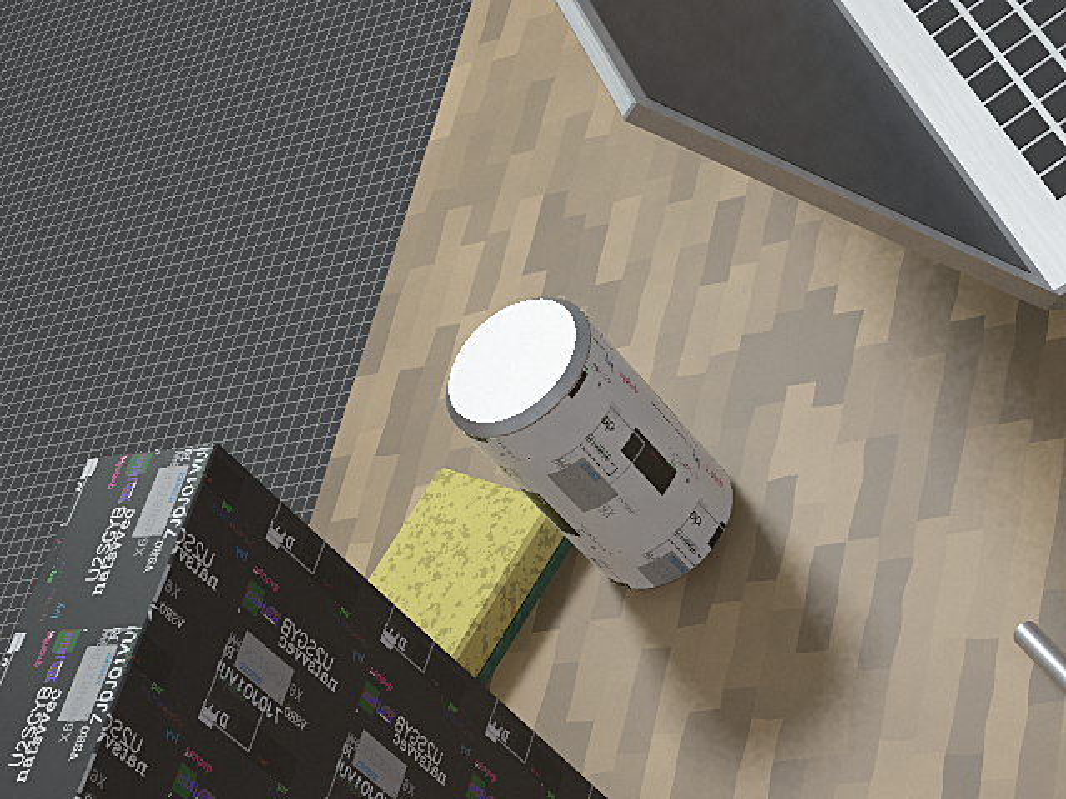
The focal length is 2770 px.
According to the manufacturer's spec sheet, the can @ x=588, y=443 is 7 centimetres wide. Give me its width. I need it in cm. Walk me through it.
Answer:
Actual size = 7.0 cm (given)
There's nothing to calculate: the width is 7.0 cm.
